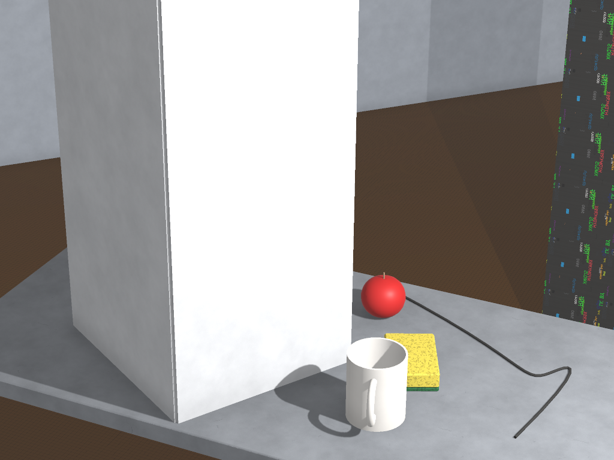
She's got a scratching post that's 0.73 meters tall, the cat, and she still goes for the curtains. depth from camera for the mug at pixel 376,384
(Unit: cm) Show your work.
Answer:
Actual size ≈ 13.0 cm
Edge pixels: (375, 431), (377, 337)
Size in pixels = √((377 - 375)² + (431 - 337)²) = 94 px
Focal length ≈ 1480 px
Distance = focal length · actual size / size in pixels = 1480 · 13.0 / 94 = 204.7 cm
